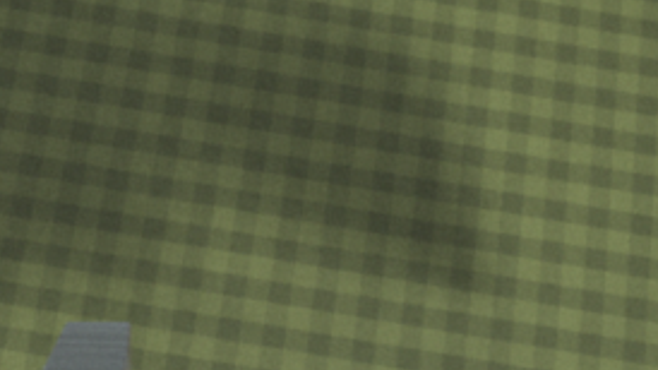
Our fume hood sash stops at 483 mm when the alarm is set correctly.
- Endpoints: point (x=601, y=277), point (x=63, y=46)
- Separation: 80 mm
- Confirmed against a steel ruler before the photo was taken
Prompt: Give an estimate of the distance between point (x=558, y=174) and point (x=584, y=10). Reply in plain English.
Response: Straight-line distance, point (x=558, y=174) to point (x=584, y=10): 26 mm.

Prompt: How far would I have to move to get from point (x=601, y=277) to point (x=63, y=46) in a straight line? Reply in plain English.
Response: Straight-line distance, point (x=601, y=277) to point (x=63, y=46): 80 mm.

